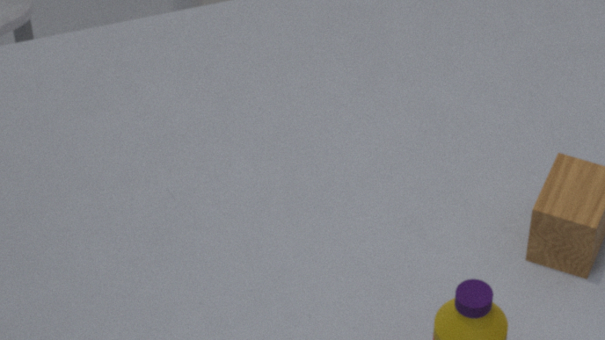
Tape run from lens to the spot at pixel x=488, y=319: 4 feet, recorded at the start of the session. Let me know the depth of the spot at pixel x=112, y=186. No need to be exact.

5 feet

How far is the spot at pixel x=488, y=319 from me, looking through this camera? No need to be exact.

4 feet

